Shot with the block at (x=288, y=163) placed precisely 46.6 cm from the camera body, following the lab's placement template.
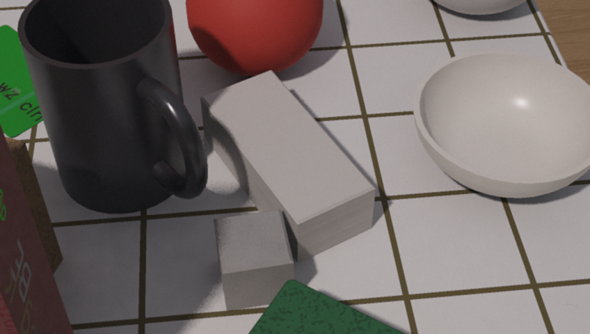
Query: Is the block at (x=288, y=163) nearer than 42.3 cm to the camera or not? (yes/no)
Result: no
